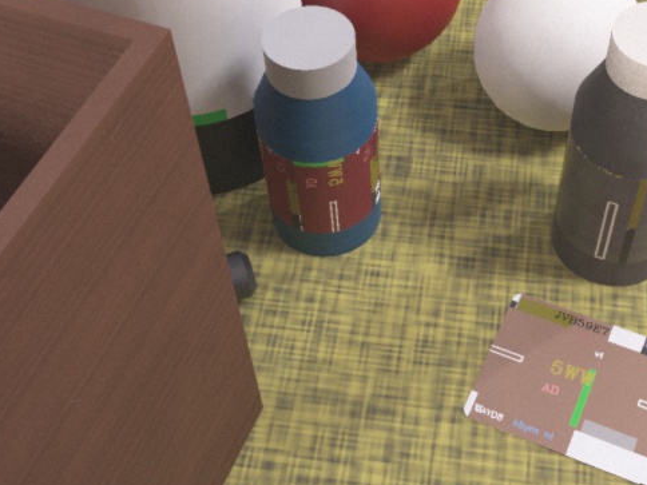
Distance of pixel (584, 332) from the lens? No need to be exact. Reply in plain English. The camera sees pixel (584, 332) at a depth of 36 cm.
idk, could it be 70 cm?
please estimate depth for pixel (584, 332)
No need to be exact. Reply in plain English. The z-distance from the camera to pixel (584, 332) is 36 cm.
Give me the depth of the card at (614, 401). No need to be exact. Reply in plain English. Relative to the camera, the card at (614, 401) sits at a depth of 34 cm.
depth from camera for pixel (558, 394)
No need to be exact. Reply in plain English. The range from the camera to pixel (558, 394) is 34 cm.
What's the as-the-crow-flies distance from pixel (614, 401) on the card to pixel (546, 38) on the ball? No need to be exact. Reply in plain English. The 3D distance between pixel (614, 401) on the card and pixel (546, 38) on the ball comes to 13 cm.
